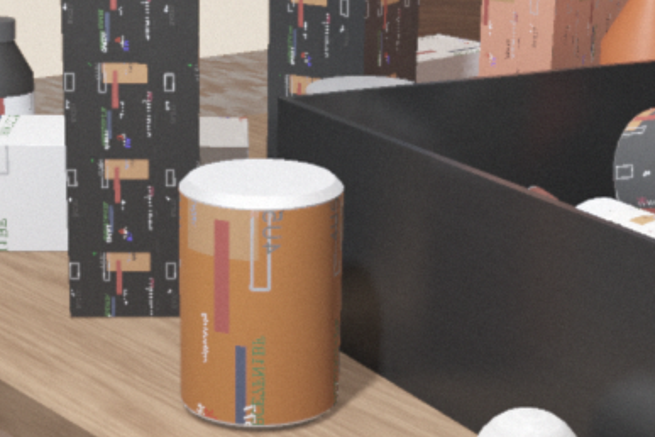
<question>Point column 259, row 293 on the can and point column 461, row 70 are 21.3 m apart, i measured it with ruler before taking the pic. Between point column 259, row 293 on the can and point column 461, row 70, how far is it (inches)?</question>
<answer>About 21.3 in, going by the photo. Is 21.3 m a typo?</answer>
